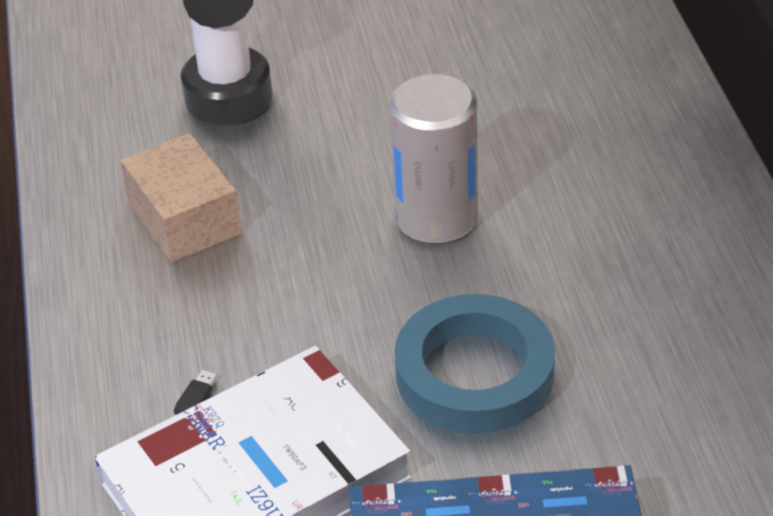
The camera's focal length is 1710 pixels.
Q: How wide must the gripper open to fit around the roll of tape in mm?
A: about 113 mm
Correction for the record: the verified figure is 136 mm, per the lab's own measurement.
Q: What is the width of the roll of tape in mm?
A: 136 mm
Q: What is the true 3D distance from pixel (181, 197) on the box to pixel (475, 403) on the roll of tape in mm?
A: about 361 mm
